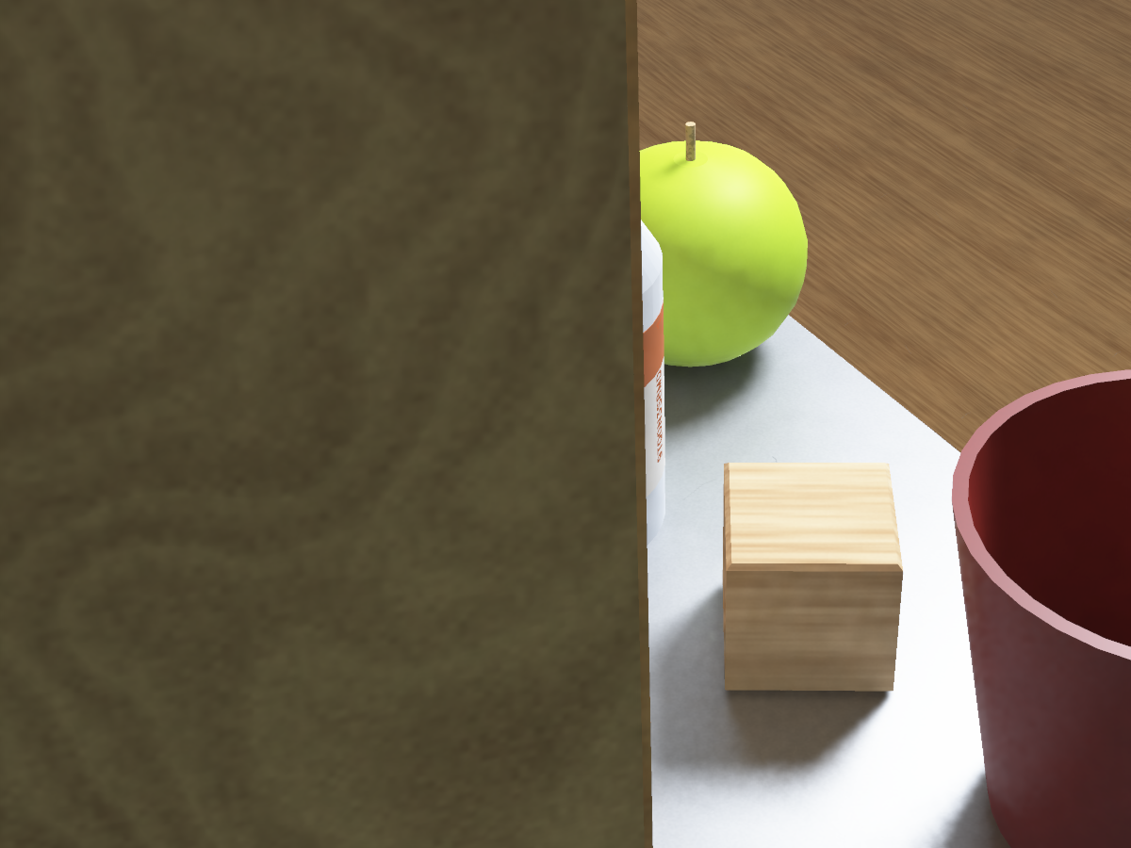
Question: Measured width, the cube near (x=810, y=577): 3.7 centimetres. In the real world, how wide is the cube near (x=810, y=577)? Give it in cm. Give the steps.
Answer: Actual size = 3.7 cm (from the question)
There's nothing to calculate: the width is 3.7 cm.
